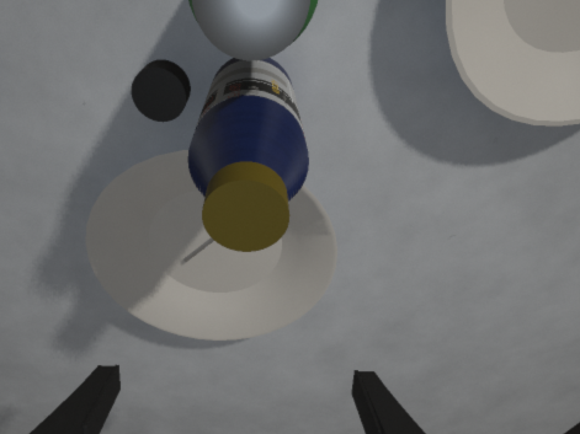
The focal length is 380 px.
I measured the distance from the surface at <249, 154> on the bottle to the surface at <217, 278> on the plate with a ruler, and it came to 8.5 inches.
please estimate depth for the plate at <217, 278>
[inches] 13.5 inches.
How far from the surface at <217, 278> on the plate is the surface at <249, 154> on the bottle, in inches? 8.5 inches.
